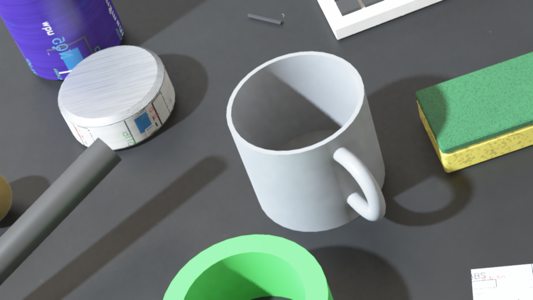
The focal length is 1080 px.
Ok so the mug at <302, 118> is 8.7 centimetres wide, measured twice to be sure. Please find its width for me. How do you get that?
Physical size = 8.7 cm (your figure)
Answer: 8.7 cm
